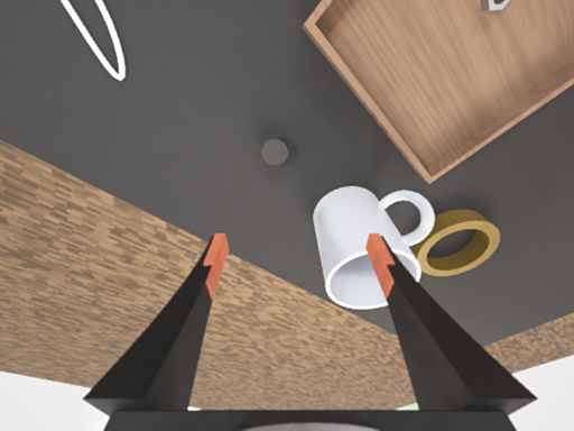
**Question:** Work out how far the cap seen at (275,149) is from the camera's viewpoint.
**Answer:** 219 mm.

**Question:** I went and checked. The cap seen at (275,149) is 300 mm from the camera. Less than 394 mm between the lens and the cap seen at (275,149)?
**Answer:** Yep.

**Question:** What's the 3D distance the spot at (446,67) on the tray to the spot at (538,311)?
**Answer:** 704 mm.

